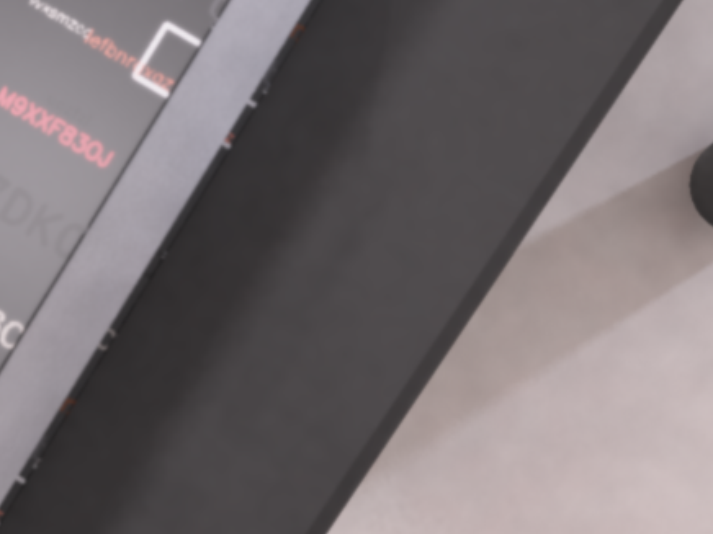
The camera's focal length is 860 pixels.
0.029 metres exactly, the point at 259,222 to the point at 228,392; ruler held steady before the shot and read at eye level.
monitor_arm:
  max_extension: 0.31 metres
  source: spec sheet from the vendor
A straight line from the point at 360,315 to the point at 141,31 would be 0.055 metres long.
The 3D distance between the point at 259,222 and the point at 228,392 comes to 0.029 metres.
